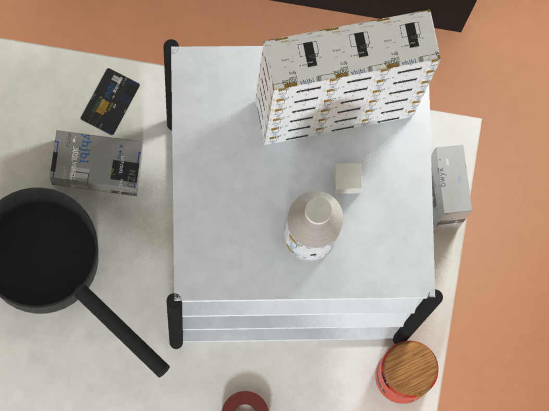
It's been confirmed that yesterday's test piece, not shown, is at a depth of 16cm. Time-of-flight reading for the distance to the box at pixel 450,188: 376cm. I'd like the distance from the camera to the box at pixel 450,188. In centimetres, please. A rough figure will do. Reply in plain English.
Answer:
Relative to the camera, the box at pixel 450,188 sits at a depth of 376cm.
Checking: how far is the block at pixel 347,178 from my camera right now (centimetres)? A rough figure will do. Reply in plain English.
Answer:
Along the camera's viewing axis, the block at pixel 347,178 is 334cm out.
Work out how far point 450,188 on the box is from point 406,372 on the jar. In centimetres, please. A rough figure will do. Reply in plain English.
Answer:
The 3D distance between point 450,188 on the box and point 406,372 on the jar comes to 30cm.
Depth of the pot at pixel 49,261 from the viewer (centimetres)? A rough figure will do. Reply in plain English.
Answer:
The pot at pixel 49,261 sits 392cm from the camera.
